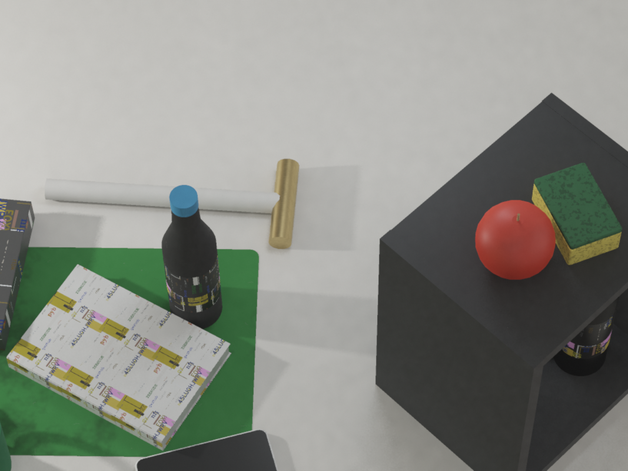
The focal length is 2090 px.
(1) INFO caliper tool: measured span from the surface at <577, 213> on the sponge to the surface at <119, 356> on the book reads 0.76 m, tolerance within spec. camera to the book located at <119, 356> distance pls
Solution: roughly 3.09 m
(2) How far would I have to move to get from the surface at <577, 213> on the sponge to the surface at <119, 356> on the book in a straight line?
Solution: 0.76 m
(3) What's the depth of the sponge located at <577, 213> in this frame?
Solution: roughly 2.71 m
